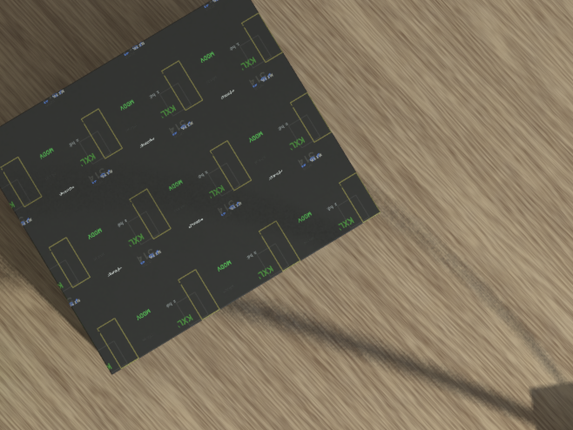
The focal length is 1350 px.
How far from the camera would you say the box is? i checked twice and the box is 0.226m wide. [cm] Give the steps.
Physical size ≈ 22.6 cm (from the question)
Edges: (42, 258), (310, 98)
Size in the image = √((310 − 42)² + (258 − 98)²) = 312 px
Depth = focal length × physical size ÷ size in the image = 1350 × 22.6 ÷ 312 = 97.8 cm
